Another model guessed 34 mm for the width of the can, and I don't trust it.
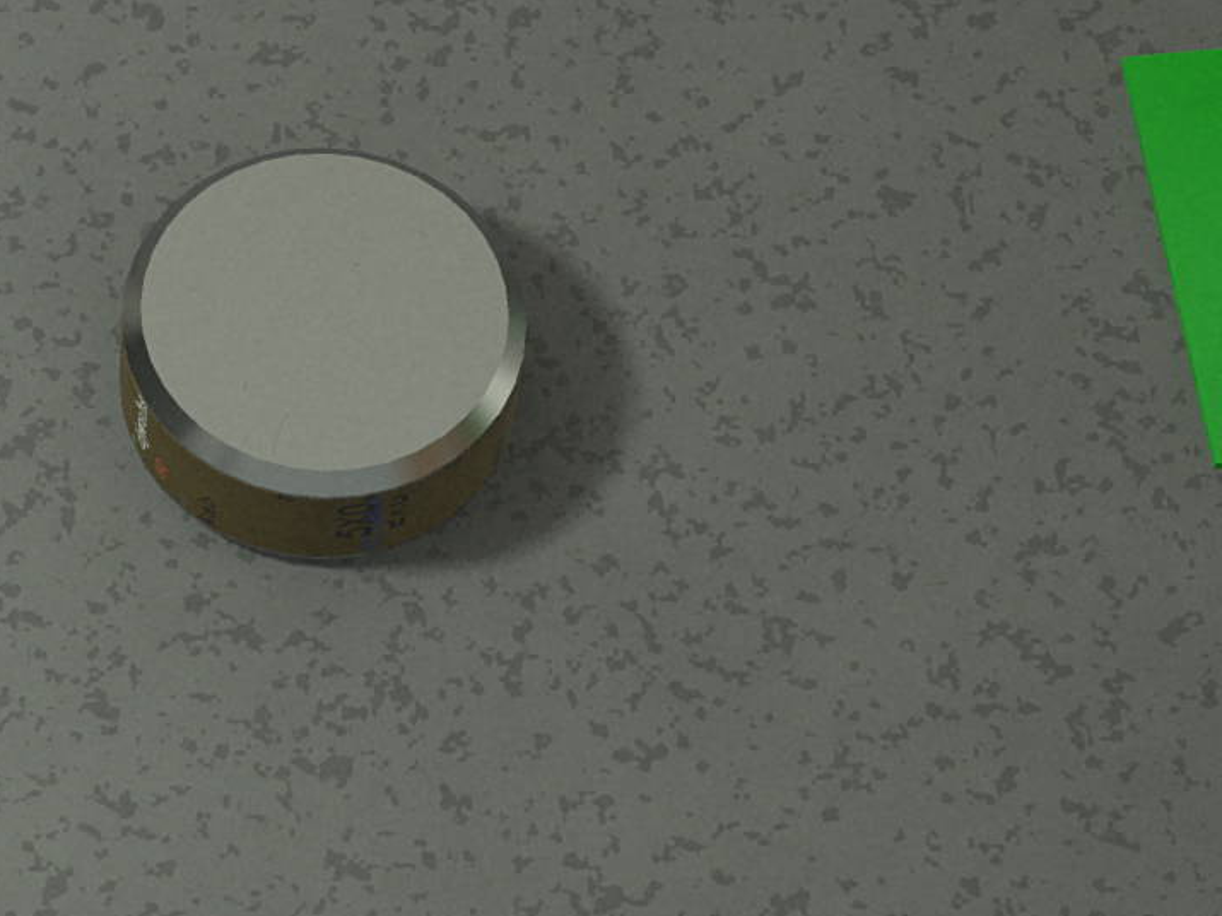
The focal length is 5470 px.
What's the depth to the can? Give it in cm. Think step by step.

Real span ≈ 8.4 cm
Edge pixels: (121, 333), (520, 373)
Span in pixels = √((520 - 121)² + (373 - 333)²) = 401 px
Depth = focal length × real span / span in pixels = 5470 × 8.4 / 401 = 114.6 cm
